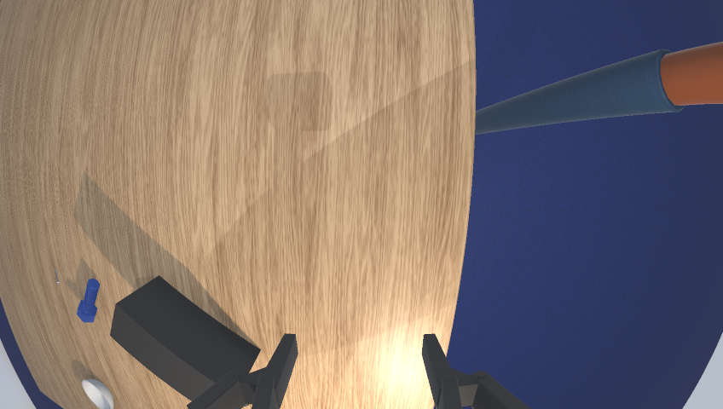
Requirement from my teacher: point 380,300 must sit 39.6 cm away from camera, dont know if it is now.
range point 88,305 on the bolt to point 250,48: 42.2 cm
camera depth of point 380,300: 30.5 cm
